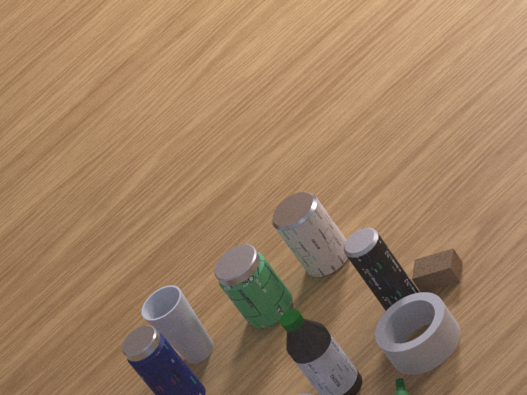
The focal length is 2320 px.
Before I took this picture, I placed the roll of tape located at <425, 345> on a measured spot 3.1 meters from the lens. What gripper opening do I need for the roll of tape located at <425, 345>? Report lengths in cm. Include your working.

Distance = 310.0 cm (as stated)
Endpoints: (386, 355), (449, 311)
Span in the image = √((449 − 386)² + (355 − 311)²) = 77 px
True span = distance × span in the image ÷ focal length = 310.0 × 77 ÷ 2320 = 10.3 cm
